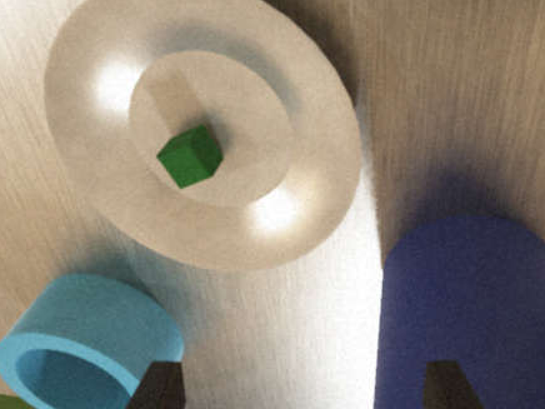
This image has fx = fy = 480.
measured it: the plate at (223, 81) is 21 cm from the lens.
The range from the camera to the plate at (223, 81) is 21 cm.
